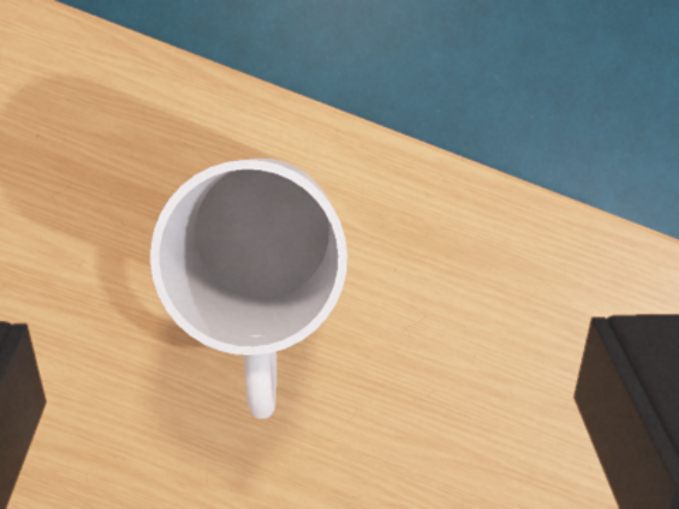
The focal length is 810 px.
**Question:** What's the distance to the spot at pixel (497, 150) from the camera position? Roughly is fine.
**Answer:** 128 cm

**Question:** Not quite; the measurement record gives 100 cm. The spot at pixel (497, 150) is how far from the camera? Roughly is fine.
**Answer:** 100 cm

